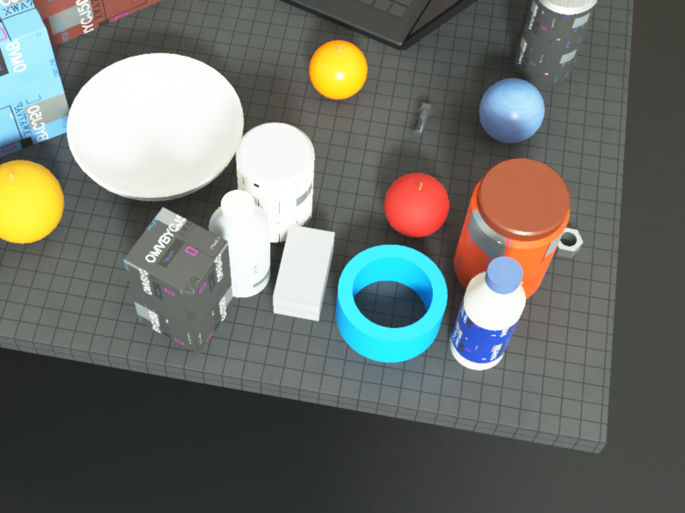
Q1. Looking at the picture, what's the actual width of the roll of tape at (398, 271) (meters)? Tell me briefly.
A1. 0.099 m wide.

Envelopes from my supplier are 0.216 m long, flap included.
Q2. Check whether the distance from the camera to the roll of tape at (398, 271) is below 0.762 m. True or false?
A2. false

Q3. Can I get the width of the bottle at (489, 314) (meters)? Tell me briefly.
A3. Something like 0.05 m.

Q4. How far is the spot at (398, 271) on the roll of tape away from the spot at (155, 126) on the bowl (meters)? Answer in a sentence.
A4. That's roughly 0.312 m.

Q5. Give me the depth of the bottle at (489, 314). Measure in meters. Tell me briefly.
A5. Maybe 0.957 m.

